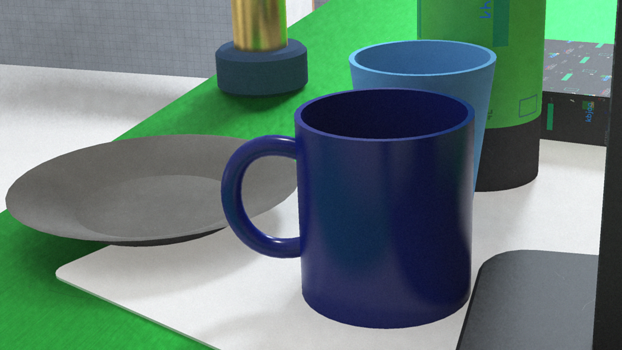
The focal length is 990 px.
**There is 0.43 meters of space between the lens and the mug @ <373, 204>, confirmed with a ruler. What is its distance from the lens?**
0.43 meters

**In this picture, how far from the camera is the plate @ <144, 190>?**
Roughly 0.61 meters

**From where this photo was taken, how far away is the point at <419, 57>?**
Roughly 0.58 meters

